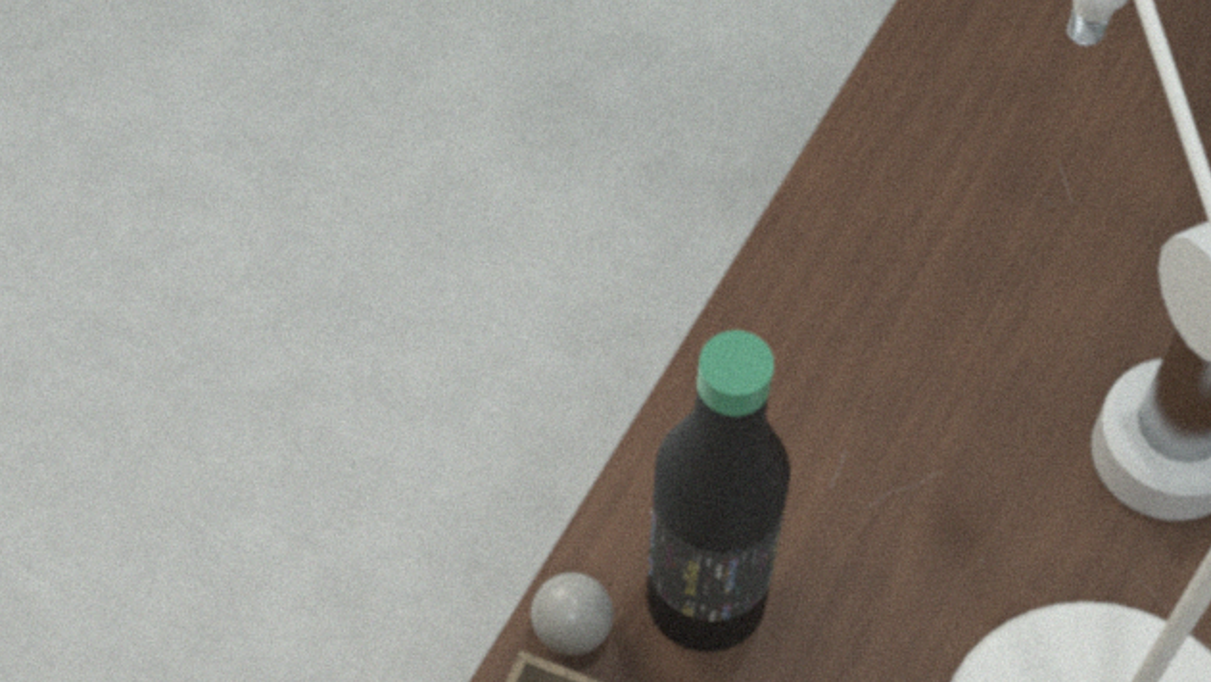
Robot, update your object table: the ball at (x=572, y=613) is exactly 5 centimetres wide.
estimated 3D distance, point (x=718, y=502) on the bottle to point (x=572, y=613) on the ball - 17 centimetres
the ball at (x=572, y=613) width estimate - 5 centimetres
